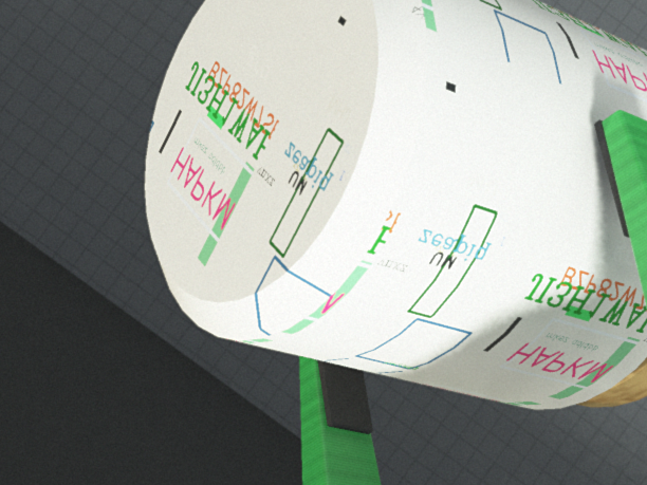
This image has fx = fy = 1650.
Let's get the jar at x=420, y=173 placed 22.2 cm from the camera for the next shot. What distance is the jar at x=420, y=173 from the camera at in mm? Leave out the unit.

286

